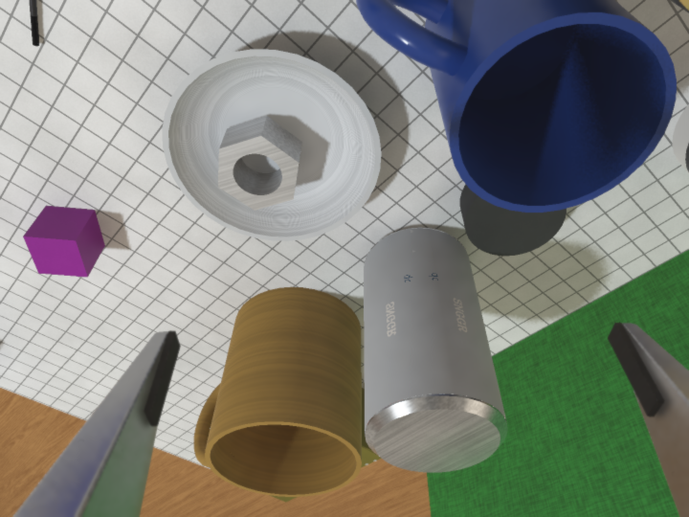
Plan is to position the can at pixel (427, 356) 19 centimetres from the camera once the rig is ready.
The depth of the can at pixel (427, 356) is 23.9 centimetres.
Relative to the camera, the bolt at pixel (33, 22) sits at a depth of 23.4 centimetres.
